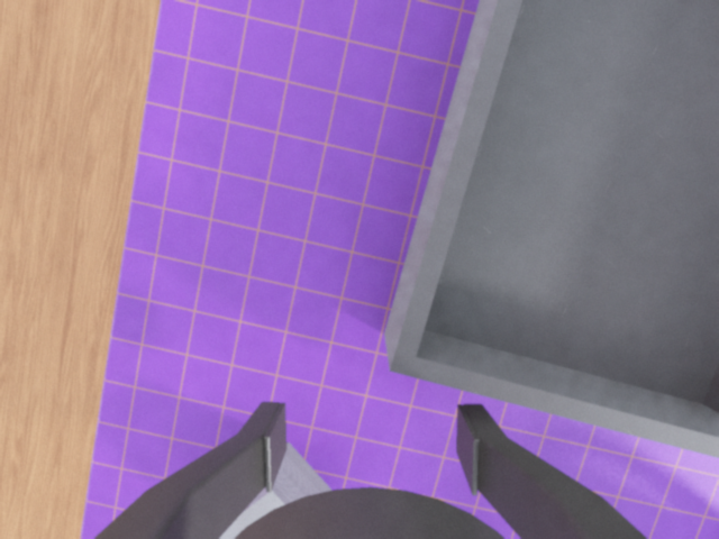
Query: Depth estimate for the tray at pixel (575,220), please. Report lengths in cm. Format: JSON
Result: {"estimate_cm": 18.2}
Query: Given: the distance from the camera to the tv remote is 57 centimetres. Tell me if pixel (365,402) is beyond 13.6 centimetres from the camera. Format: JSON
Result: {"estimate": true}
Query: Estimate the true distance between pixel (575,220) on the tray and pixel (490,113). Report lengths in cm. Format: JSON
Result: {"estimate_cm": 6.3}
